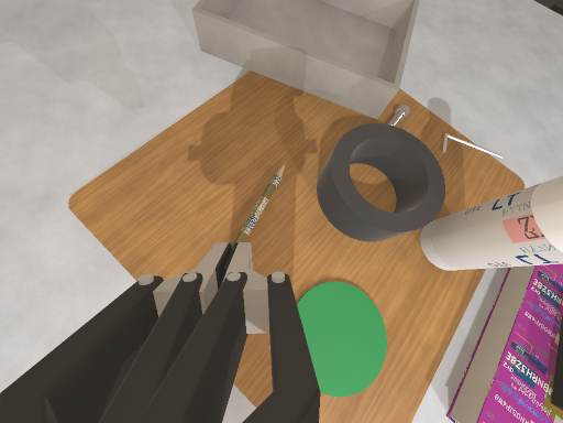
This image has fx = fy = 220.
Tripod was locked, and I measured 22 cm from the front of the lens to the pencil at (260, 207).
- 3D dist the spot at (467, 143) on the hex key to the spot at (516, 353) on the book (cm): 23.8
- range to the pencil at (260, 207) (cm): 22
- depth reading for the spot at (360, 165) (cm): 26
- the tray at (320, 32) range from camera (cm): 32
